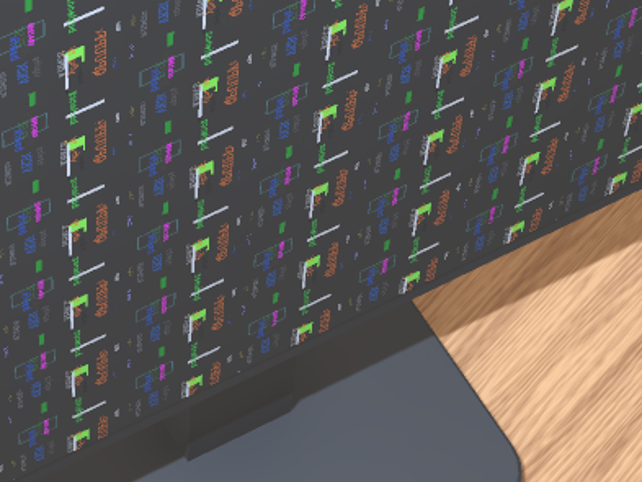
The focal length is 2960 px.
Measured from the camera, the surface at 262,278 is 123.6 cm away.
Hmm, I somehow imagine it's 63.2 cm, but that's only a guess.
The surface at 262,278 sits 123.6 cm from the camera.
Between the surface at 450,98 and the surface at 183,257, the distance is 12.6 cm.
